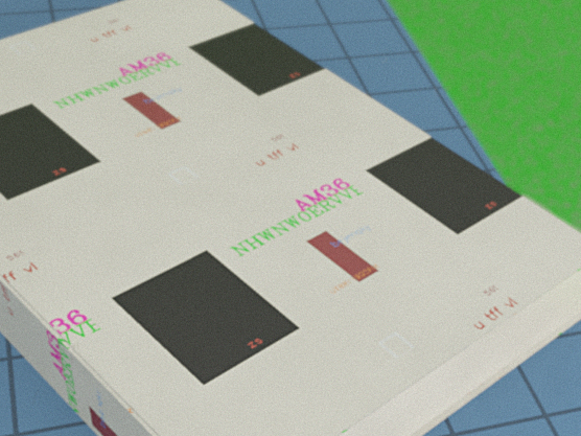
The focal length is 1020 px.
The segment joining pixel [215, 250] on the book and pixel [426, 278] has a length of 6.8 centimetres.
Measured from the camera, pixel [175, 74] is 40.8 centimetres away.
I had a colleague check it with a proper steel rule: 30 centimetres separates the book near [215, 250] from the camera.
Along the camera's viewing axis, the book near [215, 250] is 30 centimetres out.
